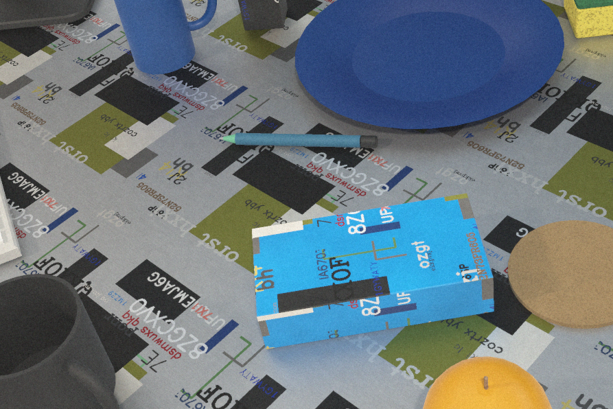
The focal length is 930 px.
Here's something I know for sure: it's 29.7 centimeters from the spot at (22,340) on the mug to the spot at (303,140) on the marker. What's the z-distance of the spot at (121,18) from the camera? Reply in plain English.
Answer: It's 93.6 centimeters away.
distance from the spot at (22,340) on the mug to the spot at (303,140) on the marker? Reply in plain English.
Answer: I get 29.7 centimeters.
